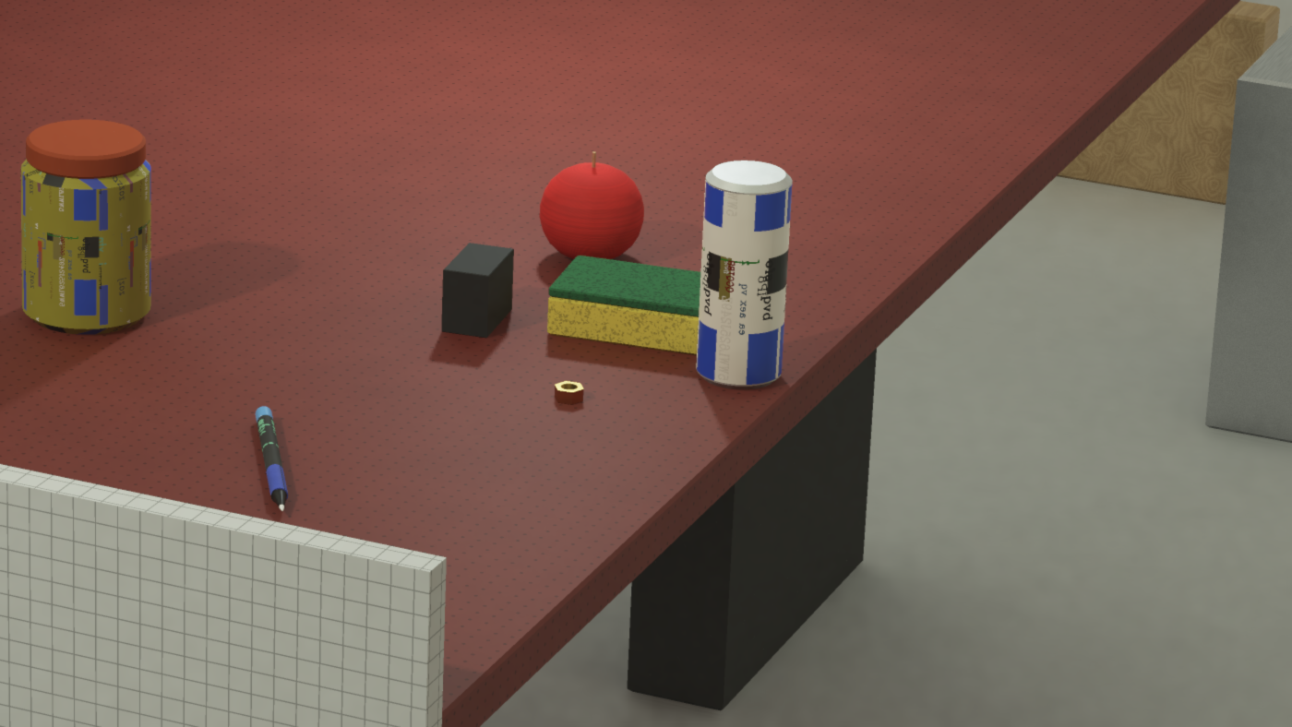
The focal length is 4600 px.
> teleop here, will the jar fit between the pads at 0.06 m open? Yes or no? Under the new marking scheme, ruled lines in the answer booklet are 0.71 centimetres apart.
no
